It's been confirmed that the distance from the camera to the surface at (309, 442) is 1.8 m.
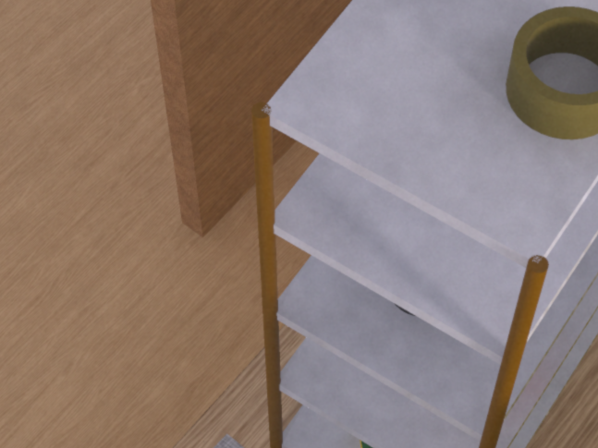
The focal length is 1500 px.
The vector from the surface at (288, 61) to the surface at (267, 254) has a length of 1.5 m.
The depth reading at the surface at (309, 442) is 1.8 m.
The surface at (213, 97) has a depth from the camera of 2.6 m.
